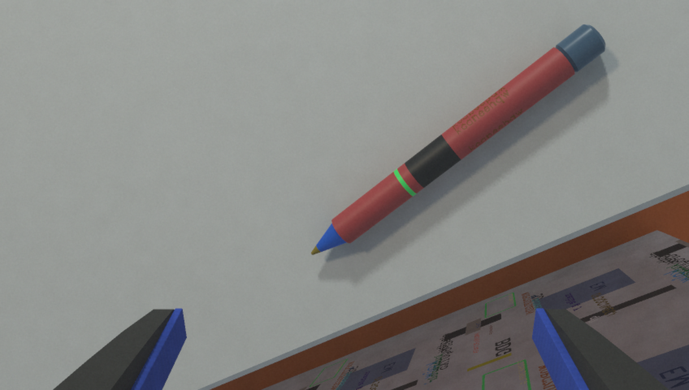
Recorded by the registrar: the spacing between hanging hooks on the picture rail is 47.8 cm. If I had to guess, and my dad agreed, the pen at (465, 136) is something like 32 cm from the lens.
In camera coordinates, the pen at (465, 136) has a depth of 15.6 cm.
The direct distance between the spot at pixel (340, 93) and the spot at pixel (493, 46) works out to 4.9 cm.
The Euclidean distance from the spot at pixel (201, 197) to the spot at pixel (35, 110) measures 7.7 cm.
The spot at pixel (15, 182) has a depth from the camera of 21 cm.
